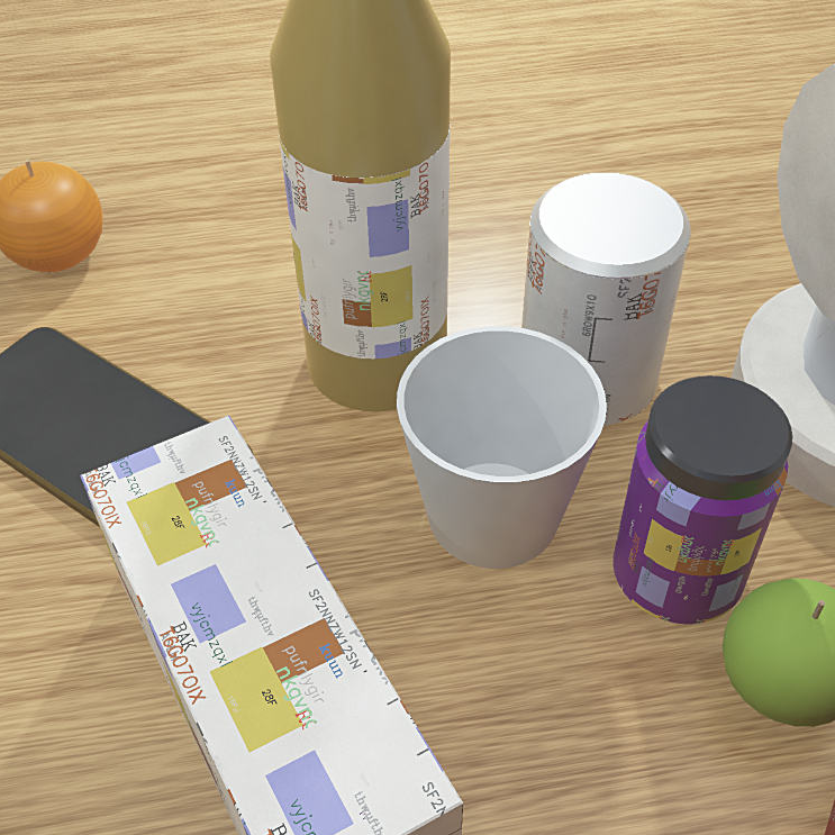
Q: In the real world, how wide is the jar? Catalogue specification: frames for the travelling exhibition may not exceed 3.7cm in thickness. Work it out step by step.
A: Distance from the camera ≈ 46.0 cm
Edges: (630, 473), (768, 525)
Size in pixels = sqrt((768 - 630)^2 + (525 - 473)^2) = 147 px
Focal length ≈ 1140 px
Physical size = distance from the camera * size in pixels / focal length = 46.0 * 147 / 1140 = 5.9 cm
